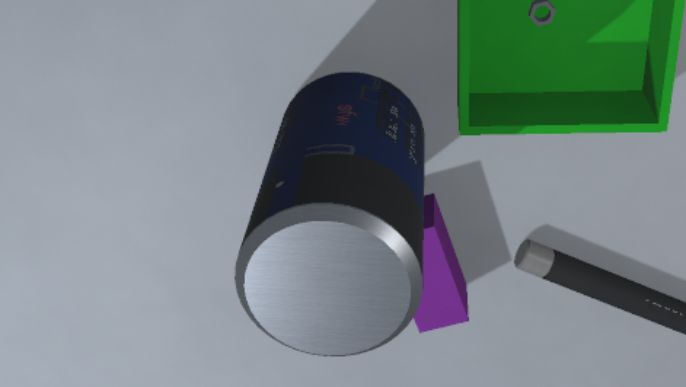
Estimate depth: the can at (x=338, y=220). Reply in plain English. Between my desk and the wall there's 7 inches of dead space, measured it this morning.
That's 11.6 inches.
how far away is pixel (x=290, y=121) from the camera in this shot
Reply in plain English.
Approximately 14.7 inches.
